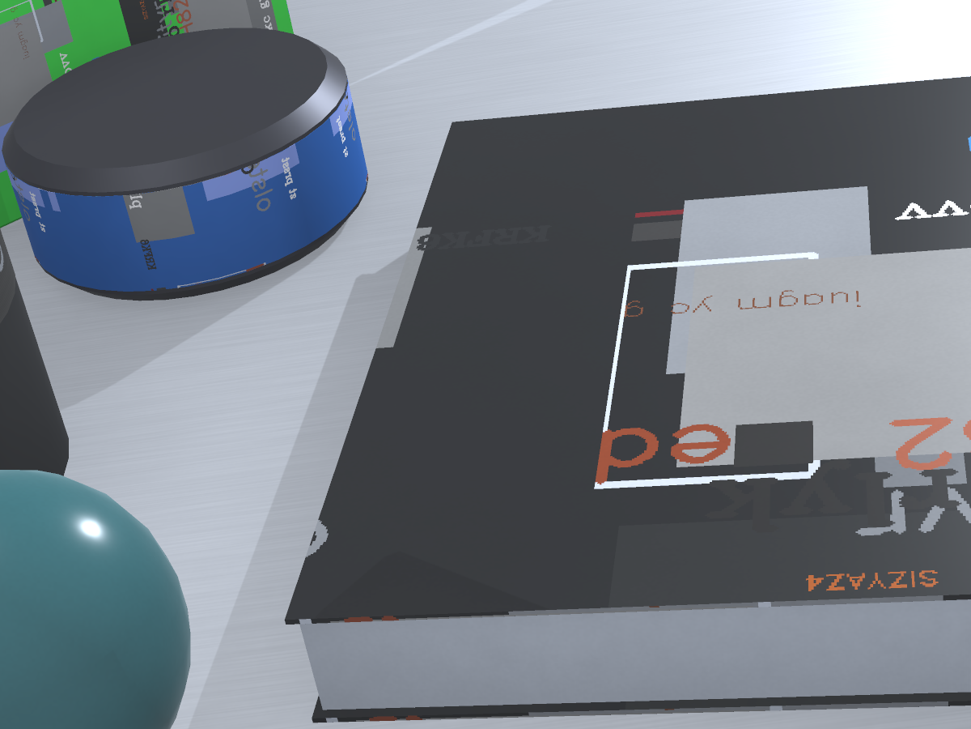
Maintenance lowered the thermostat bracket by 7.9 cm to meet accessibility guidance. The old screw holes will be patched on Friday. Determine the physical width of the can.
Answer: About 8.2 cm
